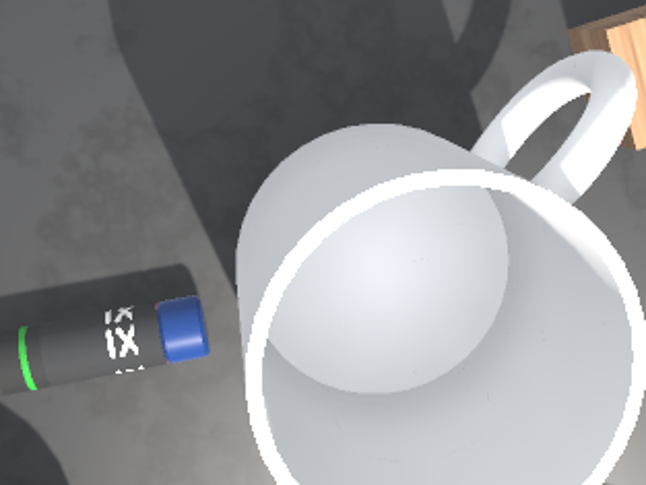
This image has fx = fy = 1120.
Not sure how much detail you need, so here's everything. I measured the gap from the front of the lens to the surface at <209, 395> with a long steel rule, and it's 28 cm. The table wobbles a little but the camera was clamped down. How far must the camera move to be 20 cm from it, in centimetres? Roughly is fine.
That comes to 8 cm.
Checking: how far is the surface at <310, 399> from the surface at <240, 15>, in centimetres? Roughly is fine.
9 cm
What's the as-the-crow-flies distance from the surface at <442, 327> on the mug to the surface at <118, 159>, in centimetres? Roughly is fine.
Straight line: 9 cm.
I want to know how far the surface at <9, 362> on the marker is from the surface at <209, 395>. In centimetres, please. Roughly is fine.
5 cm
